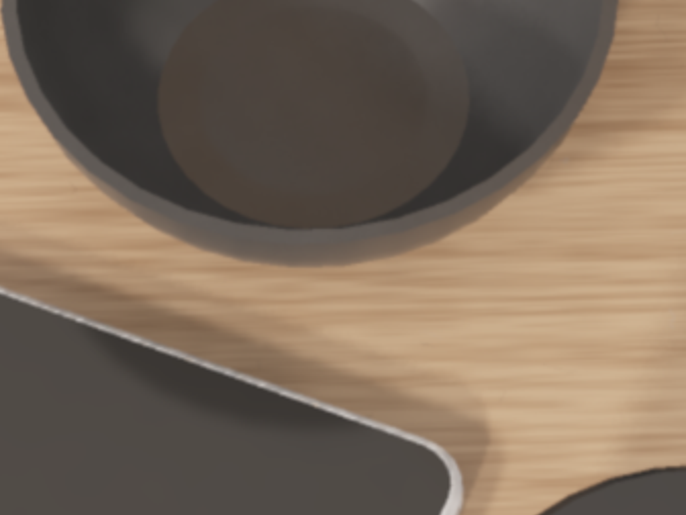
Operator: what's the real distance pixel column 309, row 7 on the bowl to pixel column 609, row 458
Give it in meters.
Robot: 0.117m
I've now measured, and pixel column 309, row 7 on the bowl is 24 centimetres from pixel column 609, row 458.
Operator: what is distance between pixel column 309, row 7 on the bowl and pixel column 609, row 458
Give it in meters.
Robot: 0.24m
